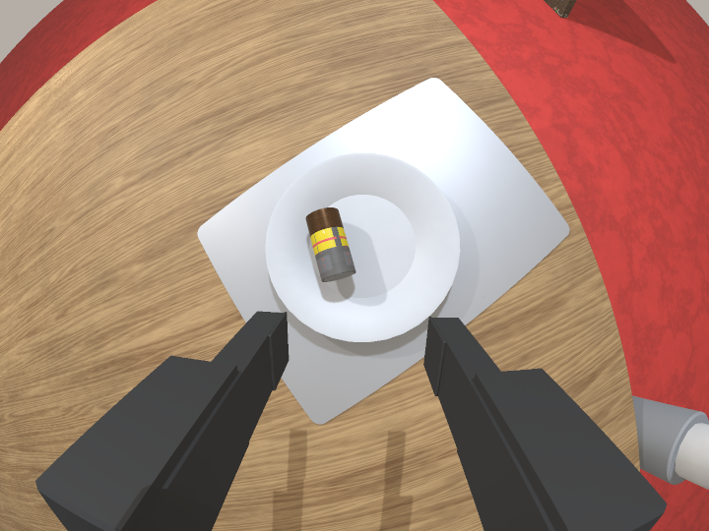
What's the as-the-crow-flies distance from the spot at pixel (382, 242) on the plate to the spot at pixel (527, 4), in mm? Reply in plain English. They're about 1882 millimeters apart.
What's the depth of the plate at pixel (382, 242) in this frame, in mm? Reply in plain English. It's roughly 251 millimeters from the lens.
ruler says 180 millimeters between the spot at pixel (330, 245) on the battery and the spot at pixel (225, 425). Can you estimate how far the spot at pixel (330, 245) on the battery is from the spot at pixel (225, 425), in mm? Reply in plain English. The stated value is 180 millimeters.
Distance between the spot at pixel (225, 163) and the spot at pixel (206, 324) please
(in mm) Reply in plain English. Straight line: 163 millimeters.
